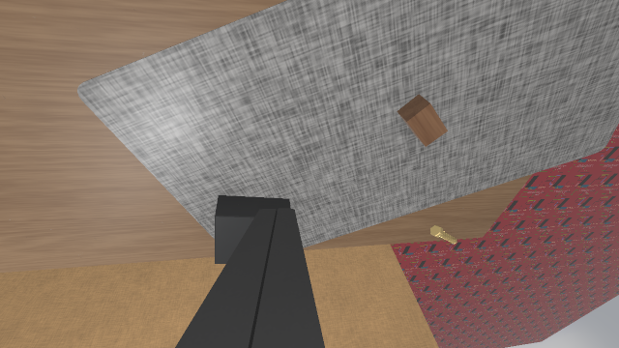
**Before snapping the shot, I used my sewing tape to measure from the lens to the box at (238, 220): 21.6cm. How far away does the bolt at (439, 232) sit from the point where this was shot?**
30cm.

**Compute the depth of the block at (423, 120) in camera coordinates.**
19.1cm.

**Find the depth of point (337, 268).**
55.1cm.

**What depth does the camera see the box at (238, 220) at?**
21.6cm.

